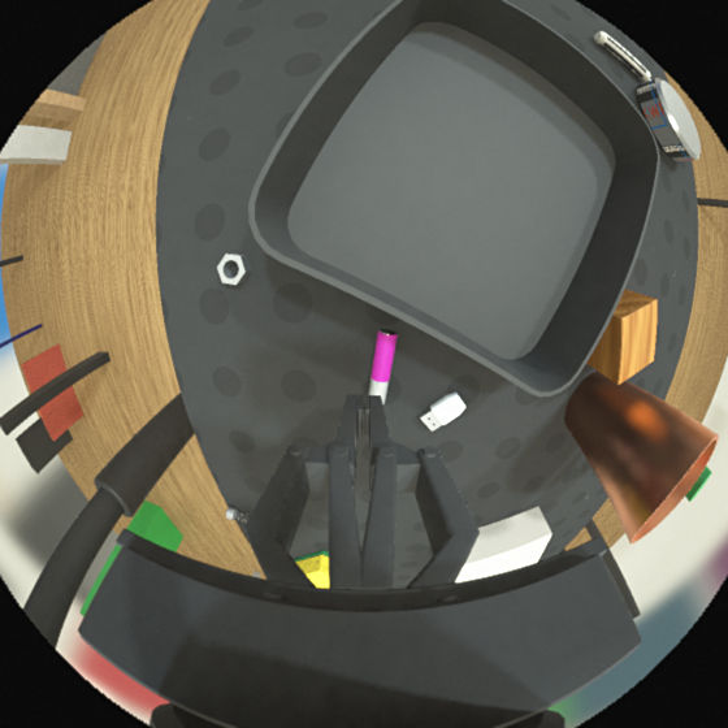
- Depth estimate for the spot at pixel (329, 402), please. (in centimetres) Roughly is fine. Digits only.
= 16
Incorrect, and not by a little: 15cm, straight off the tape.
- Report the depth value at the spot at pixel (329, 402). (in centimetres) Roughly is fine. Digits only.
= 15
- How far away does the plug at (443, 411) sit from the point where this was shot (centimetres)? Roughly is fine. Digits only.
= 14
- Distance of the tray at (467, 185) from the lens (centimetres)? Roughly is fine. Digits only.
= 10
